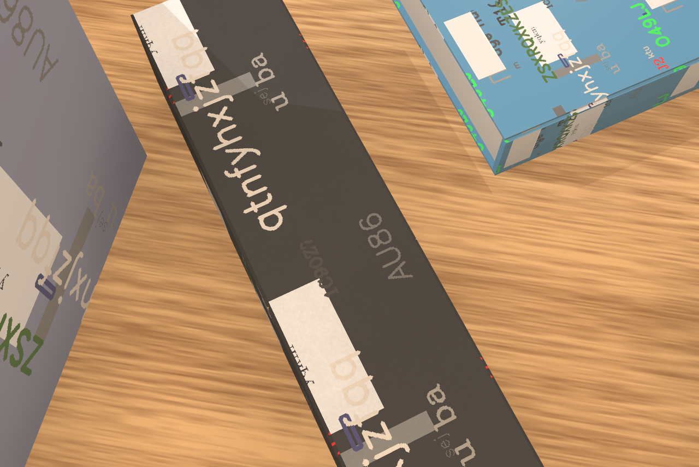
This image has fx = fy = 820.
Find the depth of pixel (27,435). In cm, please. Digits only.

21.6

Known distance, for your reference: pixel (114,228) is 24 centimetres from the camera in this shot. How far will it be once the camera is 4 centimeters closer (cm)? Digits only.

20

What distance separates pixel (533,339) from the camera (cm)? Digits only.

23

